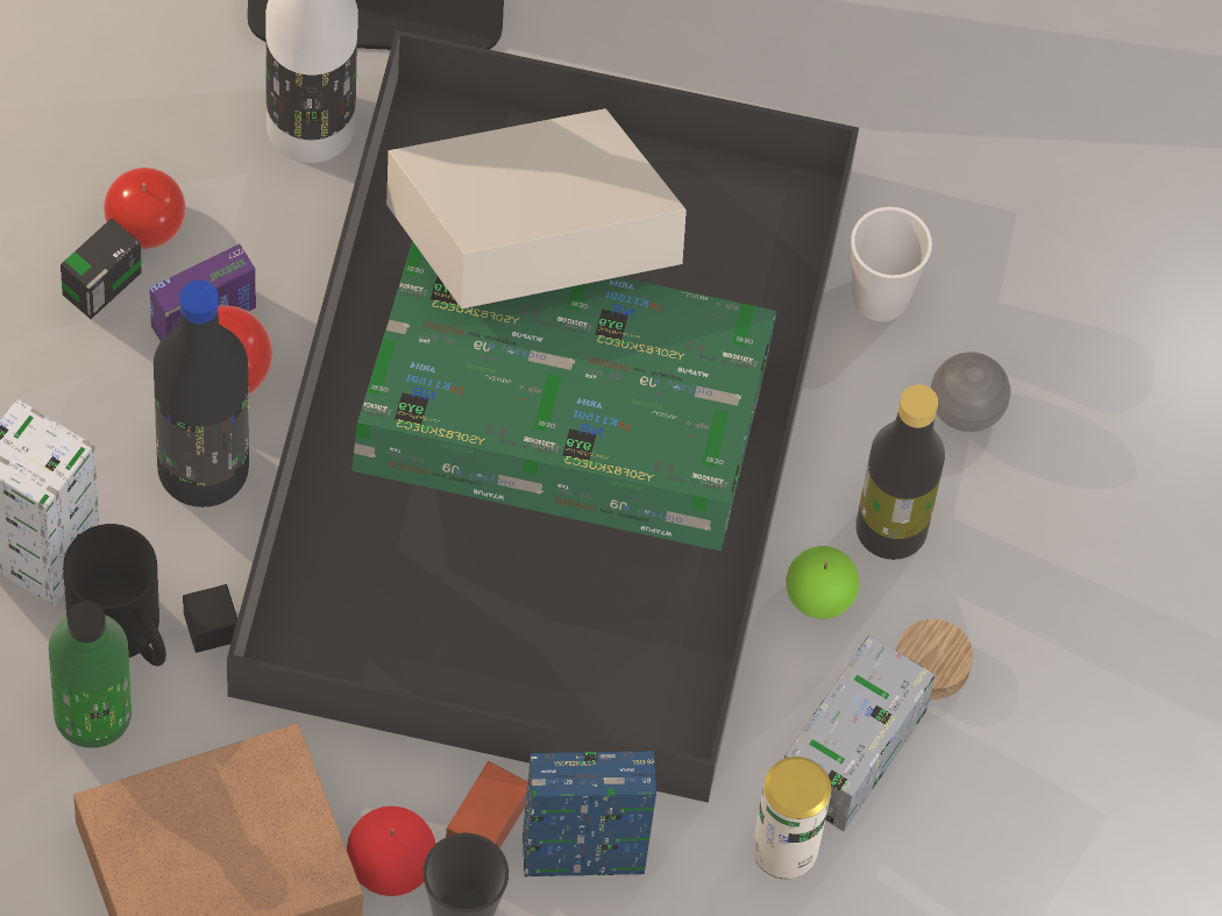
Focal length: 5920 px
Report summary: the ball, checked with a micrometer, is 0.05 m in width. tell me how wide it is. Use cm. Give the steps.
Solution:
Physical size ~ 5.0 cm (your figure)
Answer: 5.0 cm
